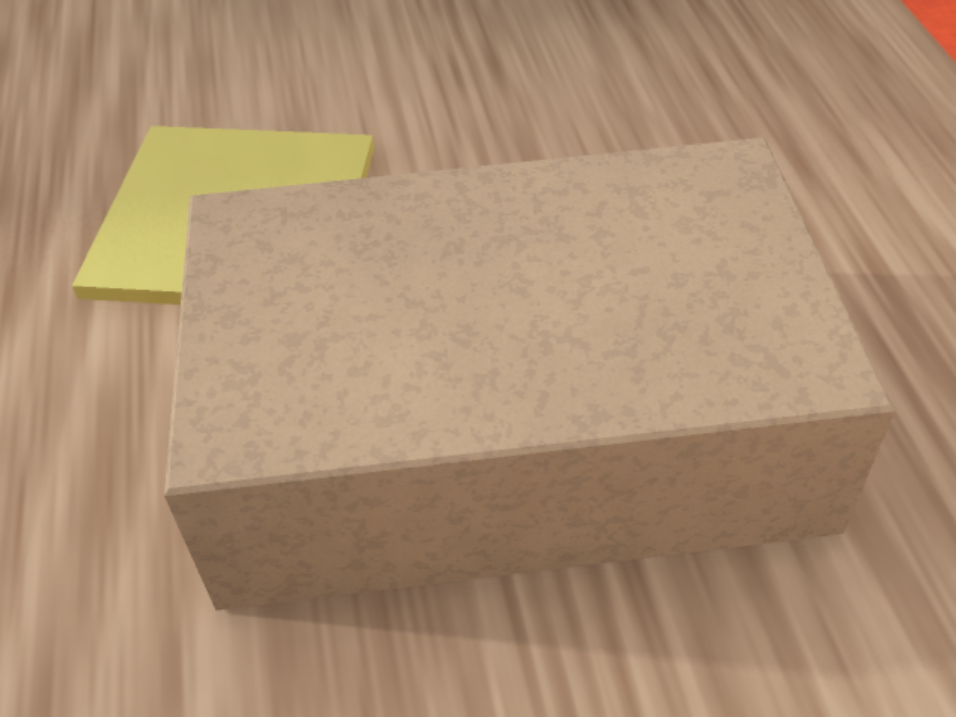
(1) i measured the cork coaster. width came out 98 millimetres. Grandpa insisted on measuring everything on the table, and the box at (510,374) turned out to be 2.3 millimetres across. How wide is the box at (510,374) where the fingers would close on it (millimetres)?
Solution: 2.3 millimetres can't be right. It looks like about 78 millimetres.
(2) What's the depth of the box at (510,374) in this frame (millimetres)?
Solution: Depth: 176 millimetres.
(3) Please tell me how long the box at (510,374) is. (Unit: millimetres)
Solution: Around 113 millimetres long.
